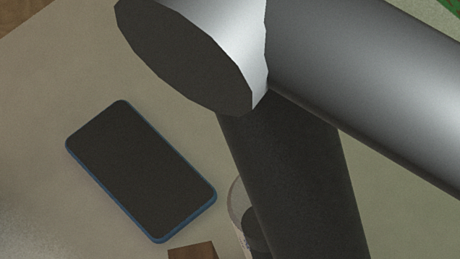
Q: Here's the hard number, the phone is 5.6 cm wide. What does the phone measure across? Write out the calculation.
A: Physical size ≈ 5.6 cm (given)
So the width is 5.6 cm.
